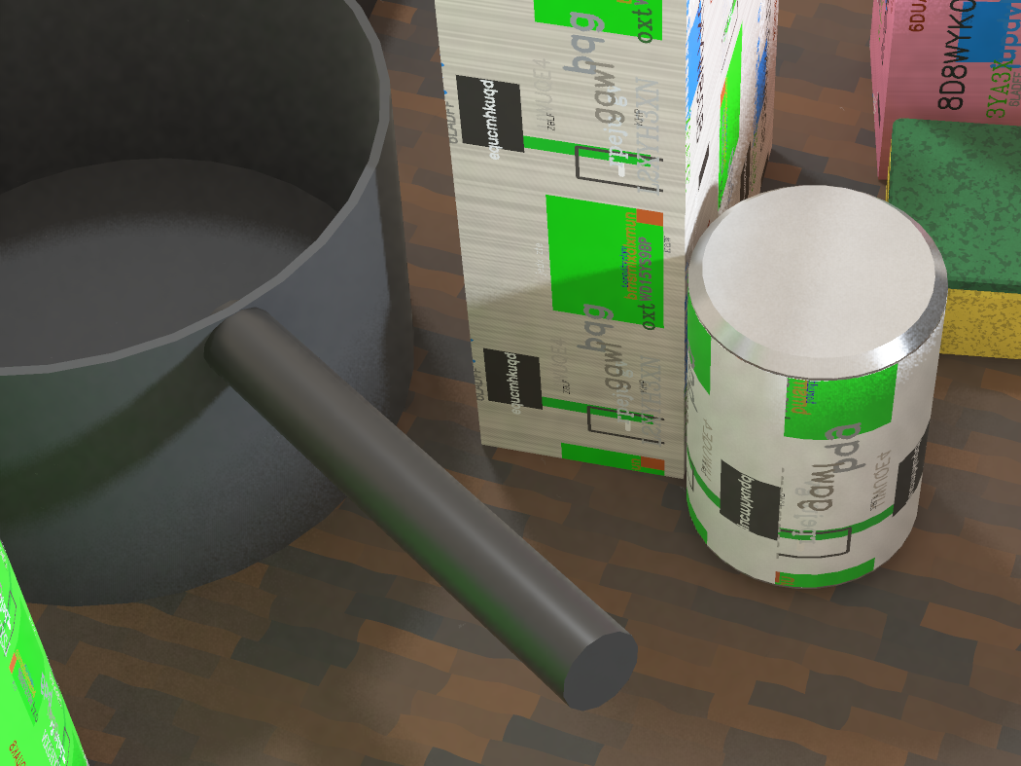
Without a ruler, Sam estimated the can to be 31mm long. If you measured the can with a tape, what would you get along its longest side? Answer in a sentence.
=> It's 126mm long.
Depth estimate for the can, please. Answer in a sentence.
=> Its depth is about 625mm.
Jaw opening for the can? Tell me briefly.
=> About 71mm.
